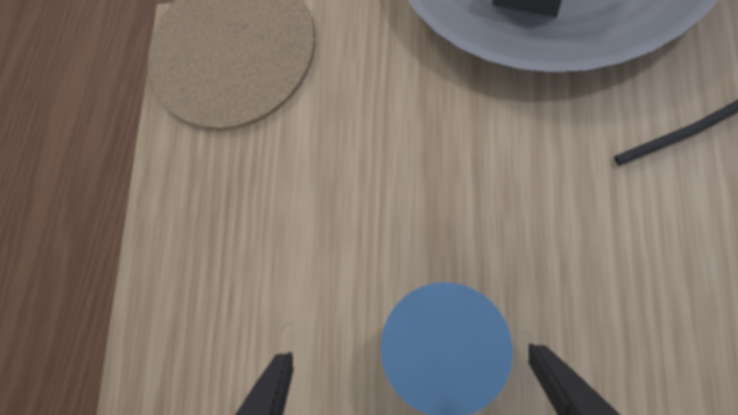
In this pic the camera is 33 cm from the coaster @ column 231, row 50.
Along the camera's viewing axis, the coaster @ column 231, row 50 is 33 cm out.
